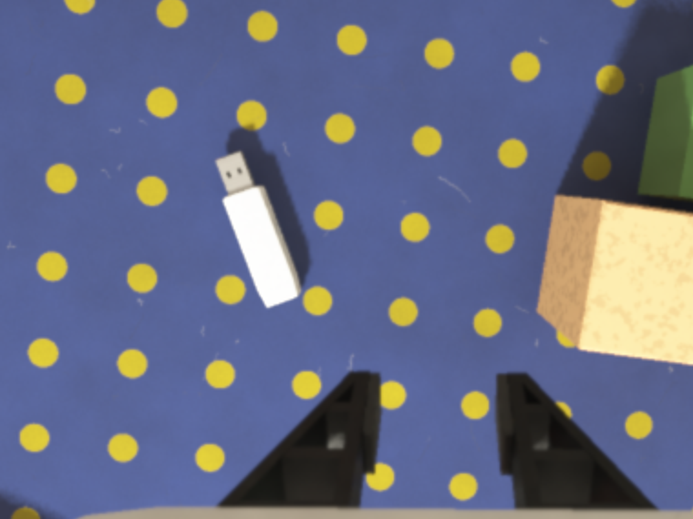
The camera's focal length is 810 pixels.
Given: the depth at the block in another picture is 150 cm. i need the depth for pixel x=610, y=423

27 cm.

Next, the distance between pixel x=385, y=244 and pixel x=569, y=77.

8.2 cm.

